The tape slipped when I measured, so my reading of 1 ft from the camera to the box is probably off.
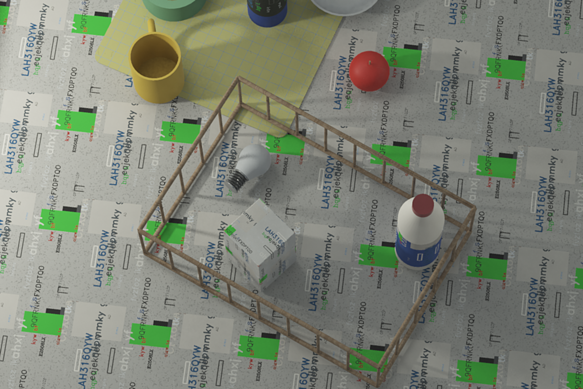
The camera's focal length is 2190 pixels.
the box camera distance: 10 ft
